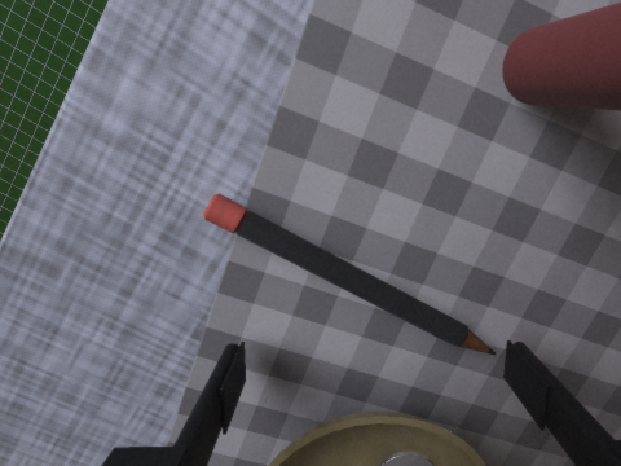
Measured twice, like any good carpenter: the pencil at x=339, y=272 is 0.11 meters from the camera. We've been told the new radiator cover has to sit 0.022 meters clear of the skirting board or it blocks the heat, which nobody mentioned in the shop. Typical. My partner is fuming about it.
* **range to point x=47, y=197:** 0.11 meters.
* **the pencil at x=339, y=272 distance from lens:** 0.11 meters.
